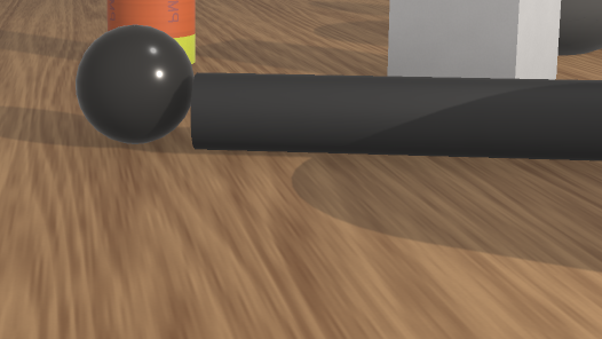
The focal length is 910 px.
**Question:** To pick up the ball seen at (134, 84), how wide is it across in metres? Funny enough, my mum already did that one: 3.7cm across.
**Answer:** 0.037

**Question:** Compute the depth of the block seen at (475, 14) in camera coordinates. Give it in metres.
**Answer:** 0.383

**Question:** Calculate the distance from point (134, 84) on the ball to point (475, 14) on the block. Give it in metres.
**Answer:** 0.169

